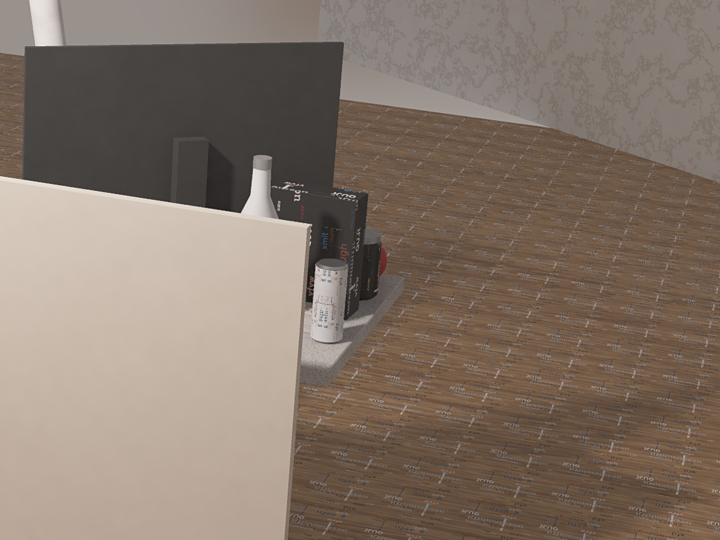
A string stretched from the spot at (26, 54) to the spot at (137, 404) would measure 0.61 m.
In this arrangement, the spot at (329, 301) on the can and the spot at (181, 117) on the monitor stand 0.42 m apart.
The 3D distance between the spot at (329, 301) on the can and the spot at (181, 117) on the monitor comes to 0.42 m.
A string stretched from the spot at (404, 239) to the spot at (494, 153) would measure 1.37 m.
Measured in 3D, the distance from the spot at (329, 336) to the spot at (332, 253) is 0.17 m.
